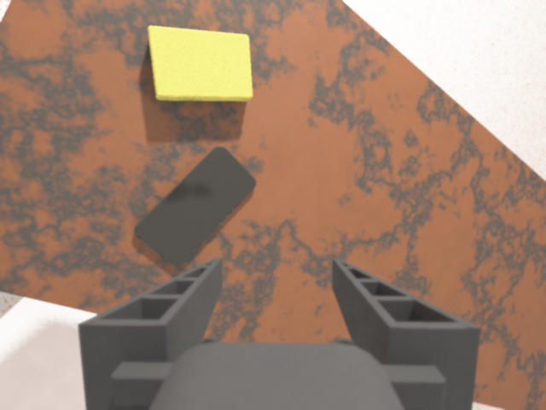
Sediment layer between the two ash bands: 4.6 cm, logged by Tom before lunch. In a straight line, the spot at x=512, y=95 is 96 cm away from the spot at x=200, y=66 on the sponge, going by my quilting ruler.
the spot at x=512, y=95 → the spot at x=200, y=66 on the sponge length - 96 cm
